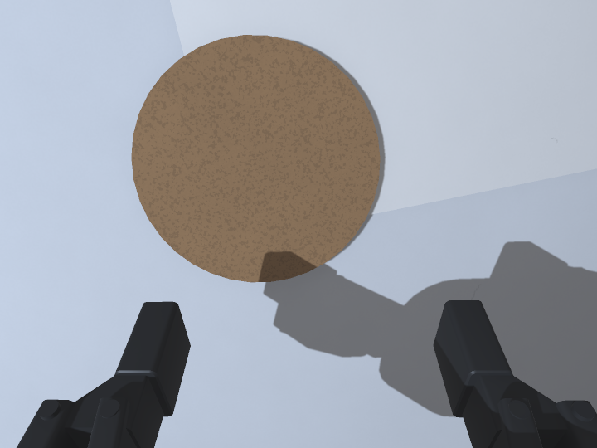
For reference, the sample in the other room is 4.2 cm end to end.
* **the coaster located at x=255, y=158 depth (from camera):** 16.9 cm
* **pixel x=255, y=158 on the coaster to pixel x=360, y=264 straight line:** 6.7 cm
